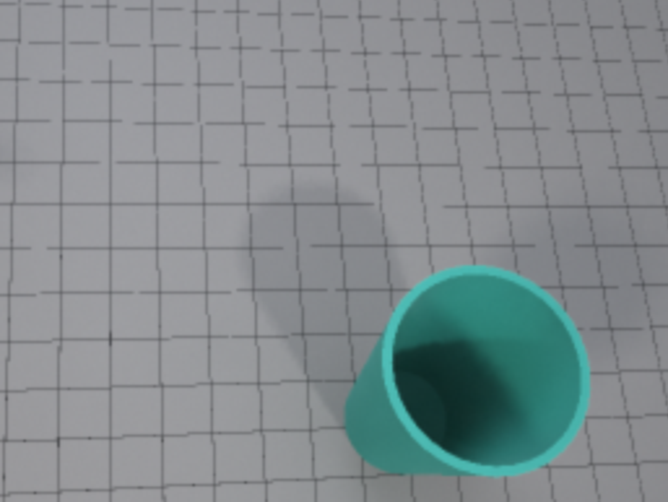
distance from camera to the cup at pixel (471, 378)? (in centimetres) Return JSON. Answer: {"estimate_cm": 28.9}
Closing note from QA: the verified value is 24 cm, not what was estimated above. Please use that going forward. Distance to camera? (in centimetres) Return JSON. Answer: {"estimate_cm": 24}
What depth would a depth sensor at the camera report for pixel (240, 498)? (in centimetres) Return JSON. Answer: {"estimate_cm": 23.4}
